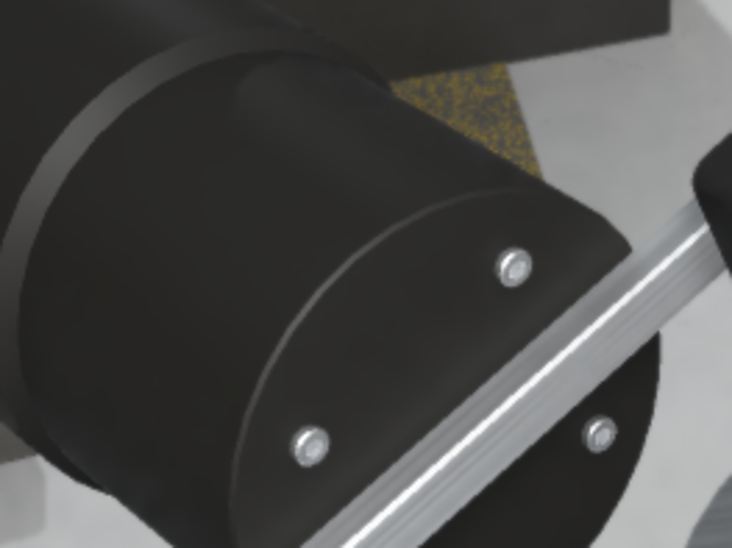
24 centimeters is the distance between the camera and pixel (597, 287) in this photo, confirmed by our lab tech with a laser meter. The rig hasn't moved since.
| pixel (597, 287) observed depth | 24 centimeters |
